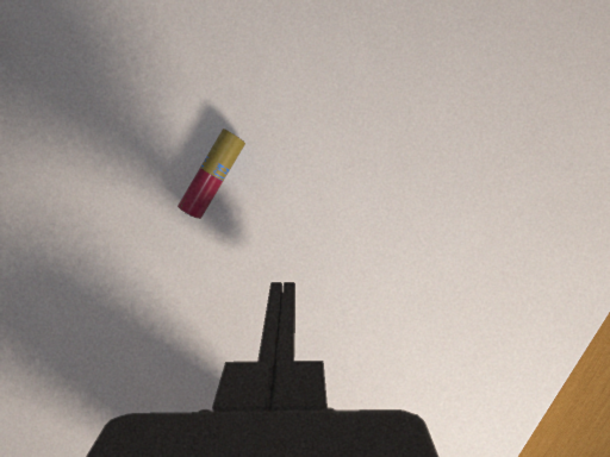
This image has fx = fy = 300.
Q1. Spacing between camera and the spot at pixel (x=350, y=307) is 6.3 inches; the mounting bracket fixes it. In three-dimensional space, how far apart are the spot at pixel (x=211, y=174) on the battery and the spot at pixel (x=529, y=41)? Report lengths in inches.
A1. Roughly 6.9 inches.

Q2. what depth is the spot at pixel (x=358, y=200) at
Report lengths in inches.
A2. Roughly 6 inches.

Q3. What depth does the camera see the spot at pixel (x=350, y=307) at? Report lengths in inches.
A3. 6.3 inches.

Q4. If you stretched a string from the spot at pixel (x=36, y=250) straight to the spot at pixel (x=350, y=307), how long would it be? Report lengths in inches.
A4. Roughly 5.9 inches.

